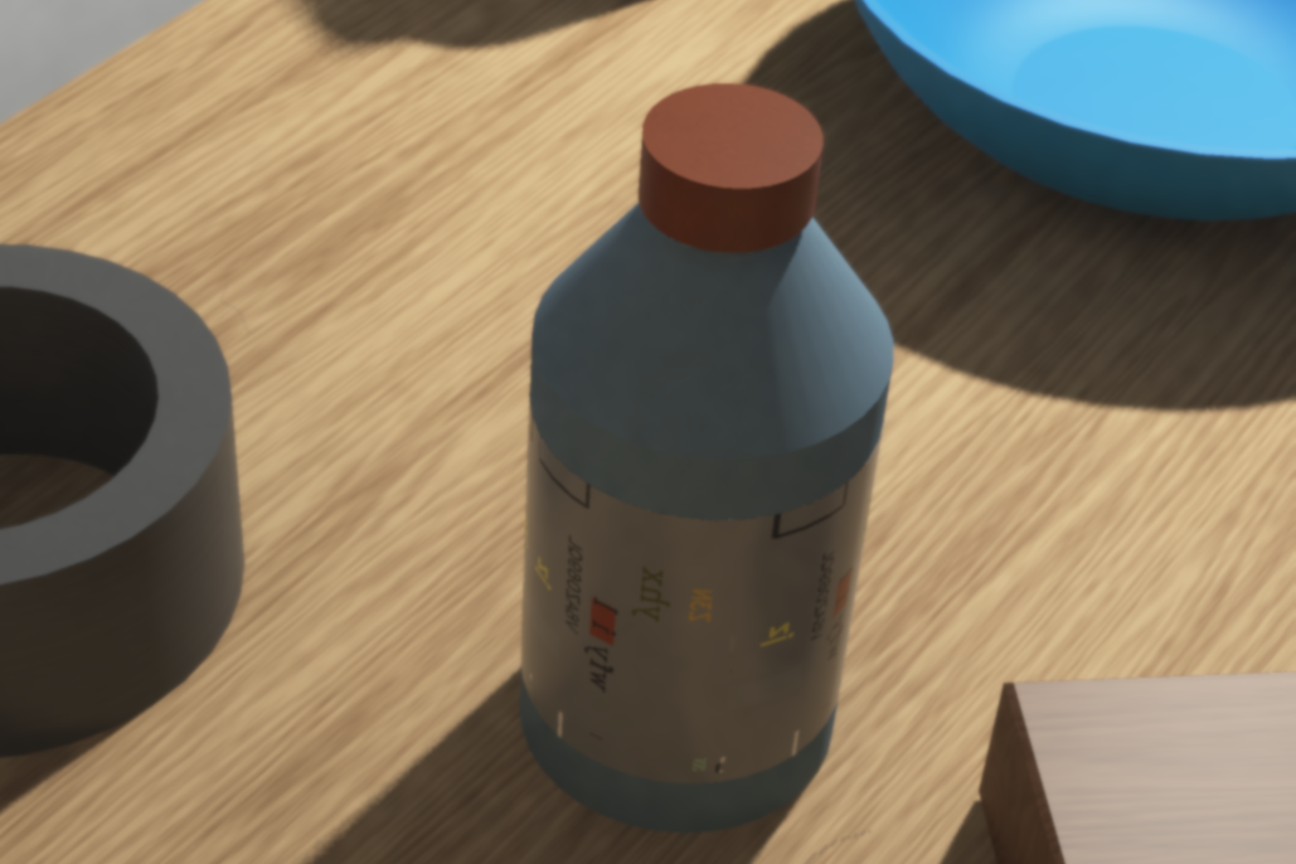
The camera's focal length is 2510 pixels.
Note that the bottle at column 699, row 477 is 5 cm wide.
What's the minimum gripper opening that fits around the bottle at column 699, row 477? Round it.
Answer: 5 cm wide.
